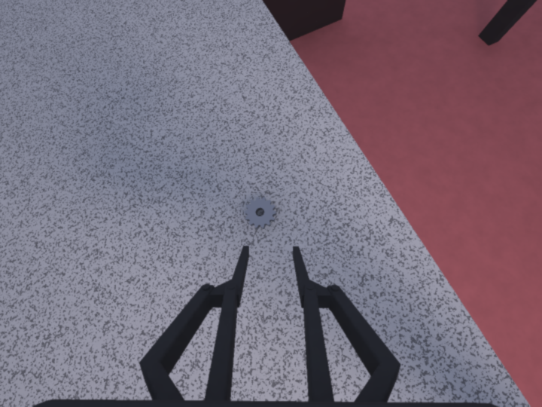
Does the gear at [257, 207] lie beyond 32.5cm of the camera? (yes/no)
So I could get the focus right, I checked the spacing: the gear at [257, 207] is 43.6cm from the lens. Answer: yes
